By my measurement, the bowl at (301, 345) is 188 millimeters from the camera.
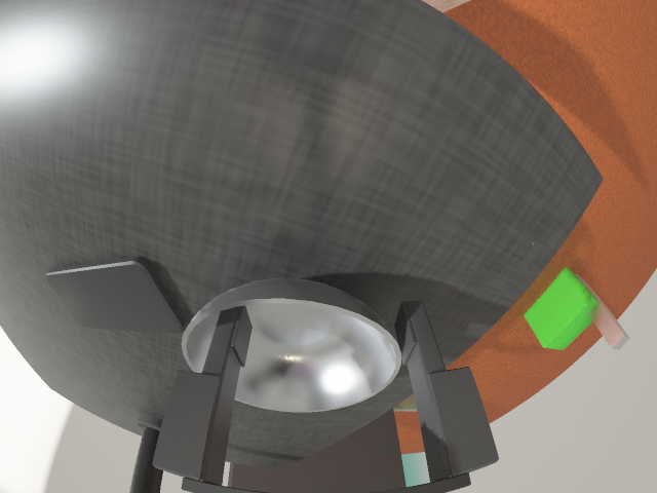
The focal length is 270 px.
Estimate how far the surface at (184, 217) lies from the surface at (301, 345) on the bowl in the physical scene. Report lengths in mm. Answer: about 121 millimeters
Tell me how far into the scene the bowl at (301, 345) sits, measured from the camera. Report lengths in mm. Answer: 188 millimeters
